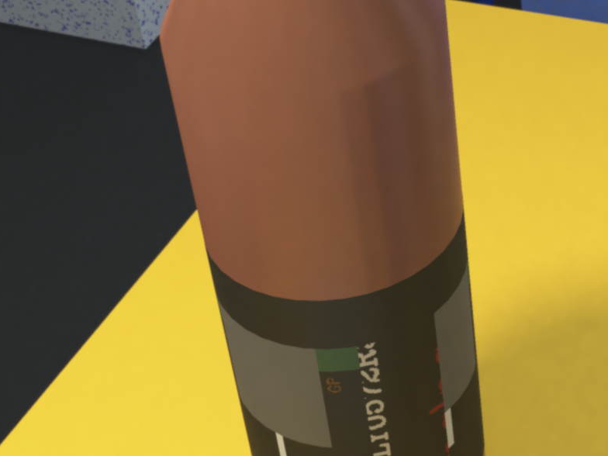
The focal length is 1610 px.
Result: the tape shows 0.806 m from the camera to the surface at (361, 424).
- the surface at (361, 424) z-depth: 0.806 m
